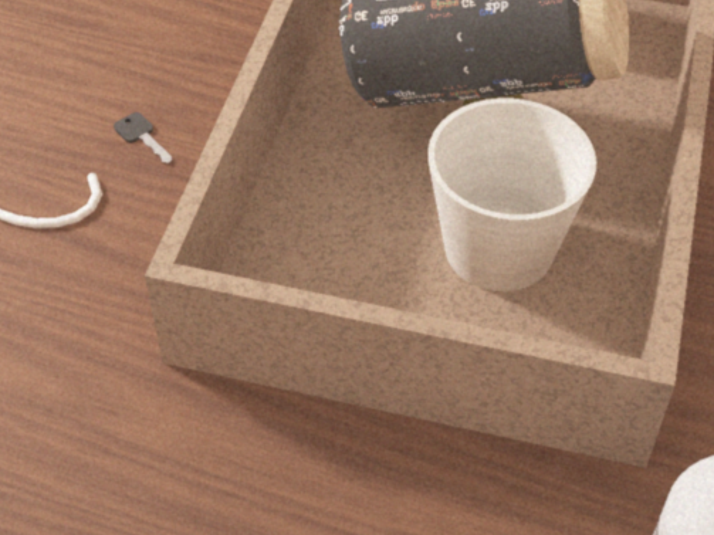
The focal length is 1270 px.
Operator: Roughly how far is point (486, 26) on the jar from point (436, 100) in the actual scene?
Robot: 6.3cm
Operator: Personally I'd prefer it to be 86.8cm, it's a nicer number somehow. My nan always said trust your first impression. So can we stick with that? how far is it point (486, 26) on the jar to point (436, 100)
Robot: 6.3cm
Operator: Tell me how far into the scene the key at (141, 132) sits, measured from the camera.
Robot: 79.2cm
